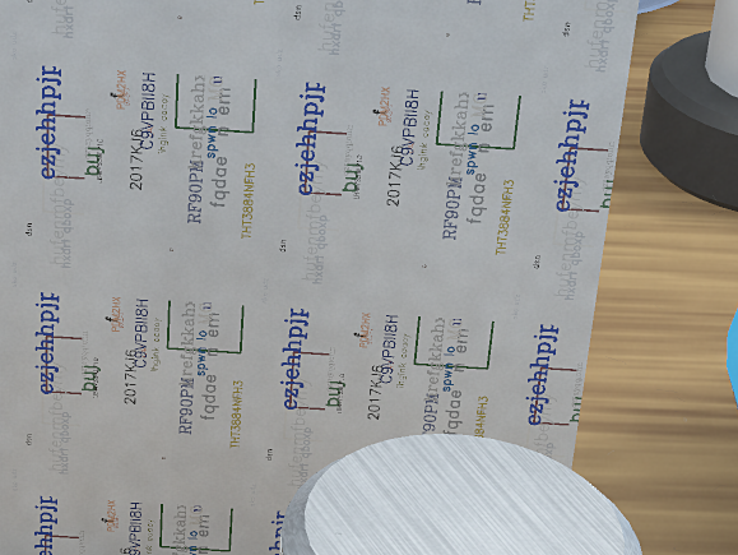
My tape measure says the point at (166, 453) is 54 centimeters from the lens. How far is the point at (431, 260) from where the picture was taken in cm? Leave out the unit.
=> 51.2
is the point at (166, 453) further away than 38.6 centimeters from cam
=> yes
